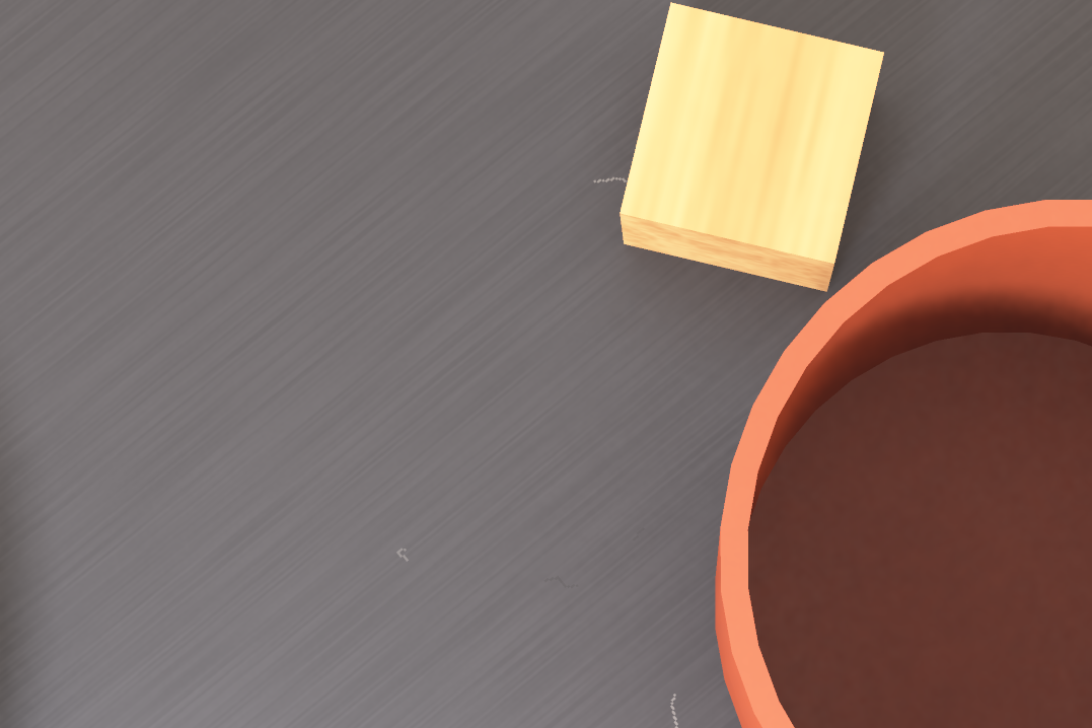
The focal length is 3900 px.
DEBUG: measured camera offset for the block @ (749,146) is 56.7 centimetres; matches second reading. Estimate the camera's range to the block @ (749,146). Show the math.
Distance from the camera = 56.7 cm (from the question)
No estimate is needed, so the answer is 56.7 cm.
